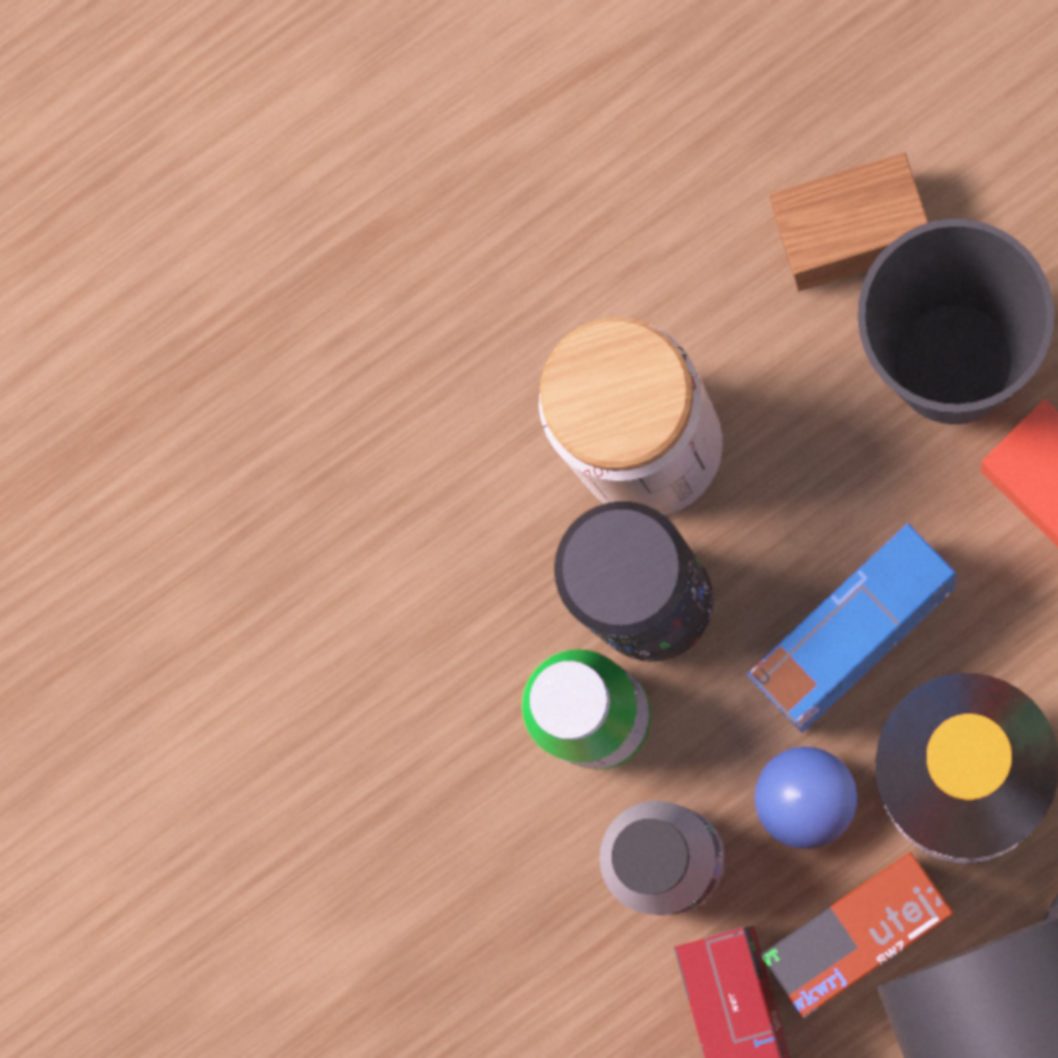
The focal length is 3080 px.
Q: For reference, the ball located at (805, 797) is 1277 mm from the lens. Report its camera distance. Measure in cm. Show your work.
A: Depth = 127.7 cm (from the question)
No estimate is needed, so the answer is 127.7 cm.
